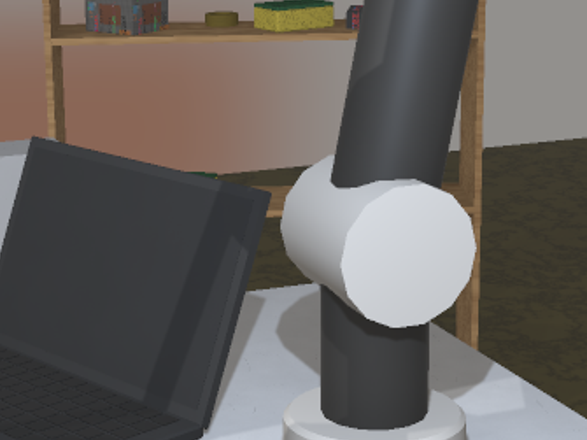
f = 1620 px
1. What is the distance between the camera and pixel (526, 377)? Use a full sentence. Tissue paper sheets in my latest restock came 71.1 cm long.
Pixel (526, 377) is at a depth of 361.7 cm.
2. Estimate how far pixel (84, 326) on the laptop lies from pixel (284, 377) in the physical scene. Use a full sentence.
As the crow flies, pixel (84, 326) on the laptop to pixel (284, 377) is 17.2 cm.
